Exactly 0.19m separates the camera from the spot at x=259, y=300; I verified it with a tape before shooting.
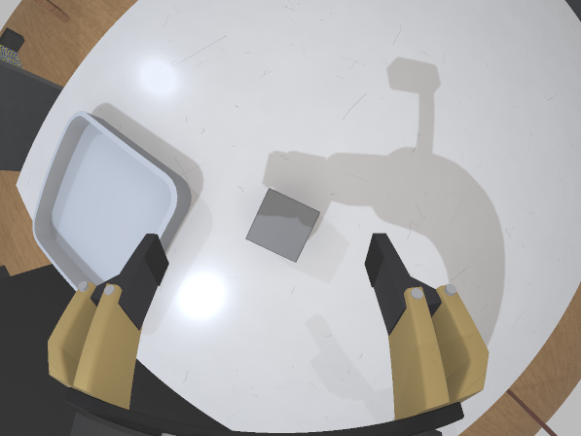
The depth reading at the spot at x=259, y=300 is 0.19m.
